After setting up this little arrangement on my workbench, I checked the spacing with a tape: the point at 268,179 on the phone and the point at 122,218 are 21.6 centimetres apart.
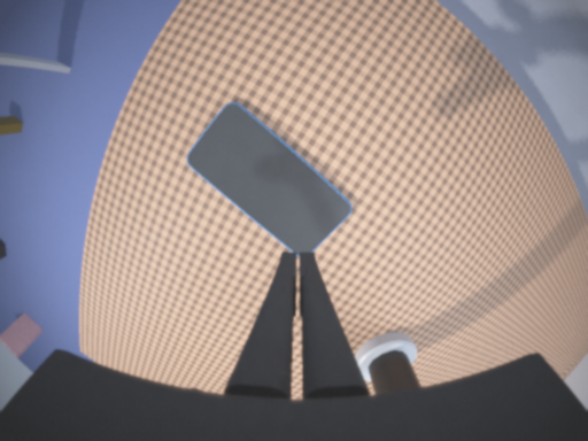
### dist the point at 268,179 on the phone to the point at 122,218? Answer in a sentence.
It comes to 21.6 centimetres.

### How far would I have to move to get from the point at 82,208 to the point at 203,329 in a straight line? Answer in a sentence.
I get 176.3 centimetres.

